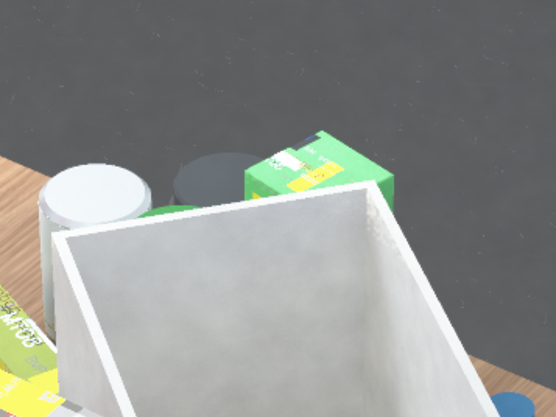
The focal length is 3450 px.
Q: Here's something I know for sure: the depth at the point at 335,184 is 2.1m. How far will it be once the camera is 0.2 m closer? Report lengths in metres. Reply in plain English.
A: Going by the figure you gave, it's 1.9 m.
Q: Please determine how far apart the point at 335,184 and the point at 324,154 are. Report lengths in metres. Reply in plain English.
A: Measured point to point, the point at 335,184 and the point at 324,154 are 0.03 m apart.
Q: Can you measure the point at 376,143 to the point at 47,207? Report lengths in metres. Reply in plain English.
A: Measured in 3D, the distance from the point at 376,143 to the point at 47,207 is 1.61 m.
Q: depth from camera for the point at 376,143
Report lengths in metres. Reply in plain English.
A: The range from the camera to the point at 376,143 is 3.8 m.
